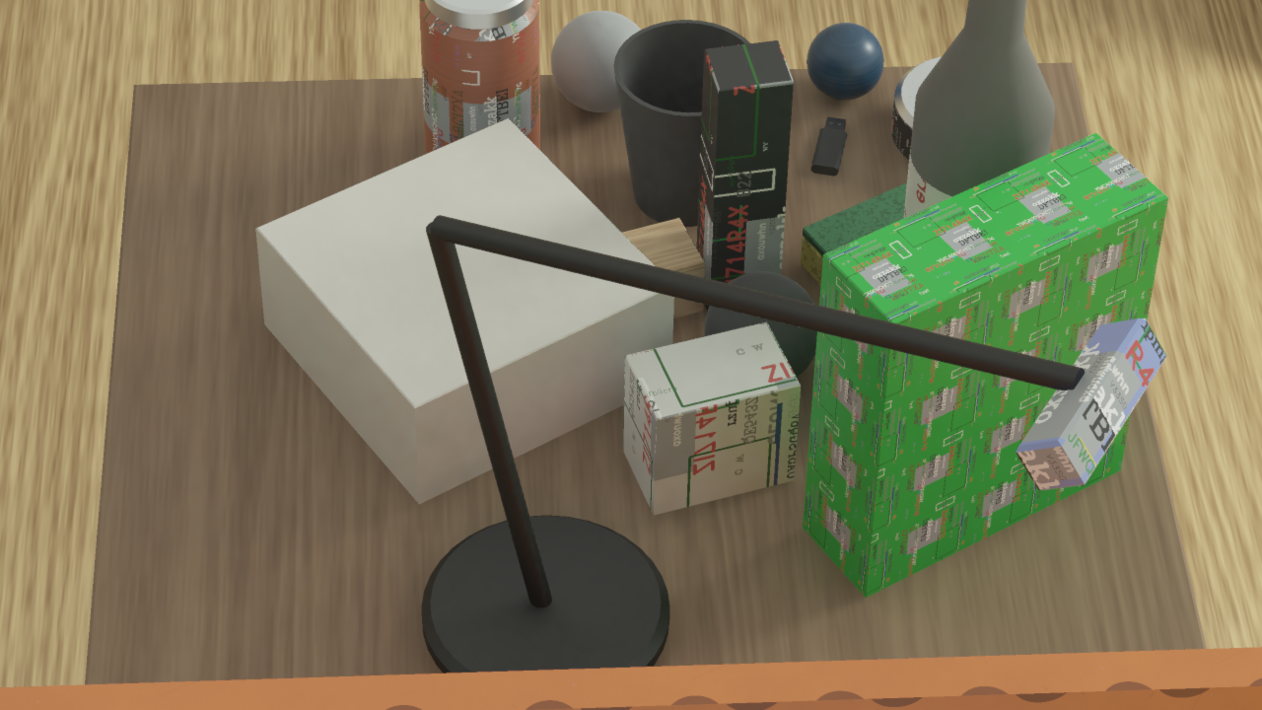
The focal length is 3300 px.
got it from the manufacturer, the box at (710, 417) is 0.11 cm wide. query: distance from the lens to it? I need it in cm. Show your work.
0.11 cm can't be right, so I'll go by the picture.
Physical size: about 10.5 cm
Edges: (623, 438), (799, 397)
Size in the image = sqrt((799 - 623)^2 + (438 - 397)^2) = 181 px
Depth = focal length * physical size / size in the image = 3300 * 10.5 / 181 = 191.4 cm
